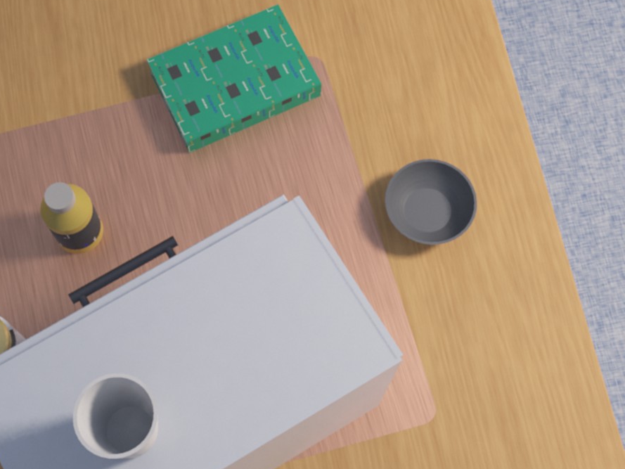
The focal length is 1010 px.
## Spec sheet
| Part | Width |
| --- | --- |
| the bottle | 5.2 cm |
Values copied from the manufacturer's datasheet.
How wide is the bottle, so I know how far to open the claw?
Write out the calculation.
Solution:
Physical size ≈ 5.2 cm (as stated)
So the width is 5.2 cm.
